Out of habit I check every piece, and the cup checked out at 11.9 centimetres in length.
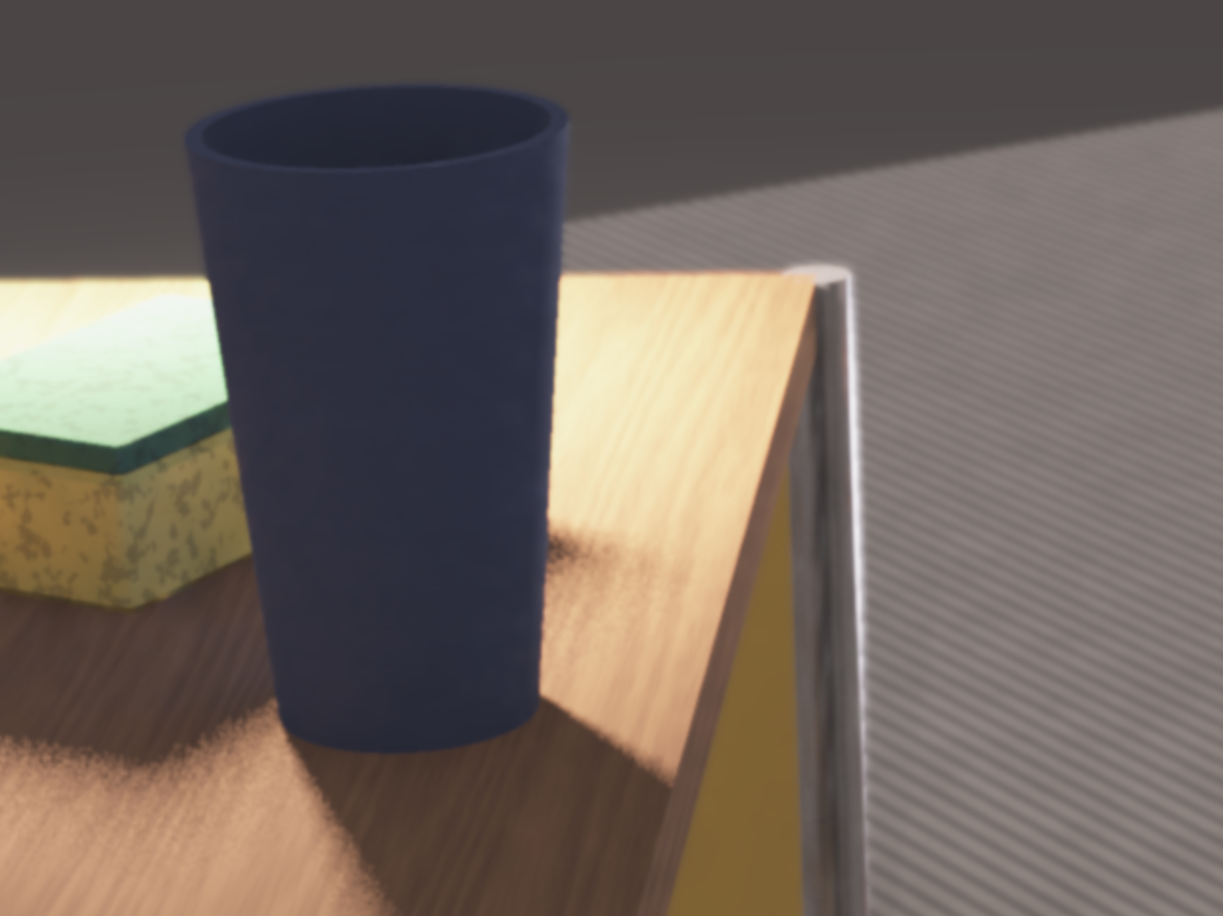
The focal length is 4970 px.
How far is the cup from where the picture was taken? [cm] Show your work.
Real span ≈ 11.9 cm (your figure)
Endpoints: (376, 85), (376, 752)
Span in pixels = 752 - 85 = 667 px
Distance = focal length × real span / span in pixels = 4970 × 11.9 / 667 = 88.7 cm
